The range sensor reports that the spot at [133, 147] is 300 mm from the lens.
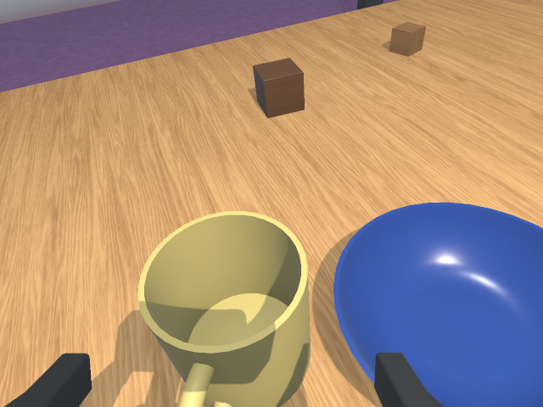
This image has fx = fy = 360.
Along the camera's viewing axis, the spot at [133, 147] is 300 mm out.
